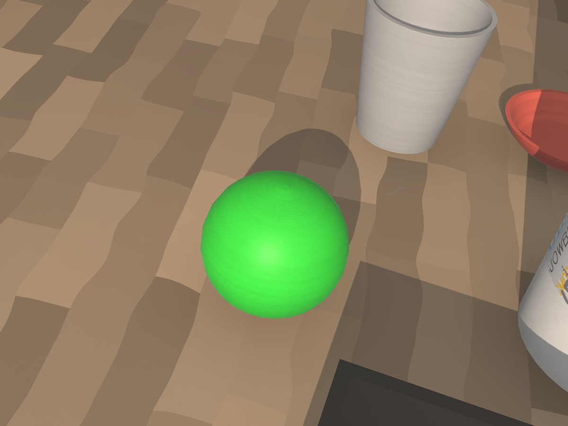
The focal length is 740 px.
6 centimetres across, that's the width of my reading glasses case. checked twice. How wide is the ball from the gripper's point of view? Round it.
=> About 6 centimetres
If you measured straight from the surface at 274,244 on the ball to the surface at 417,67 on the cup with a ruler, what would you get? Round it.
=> About 16 centimetres
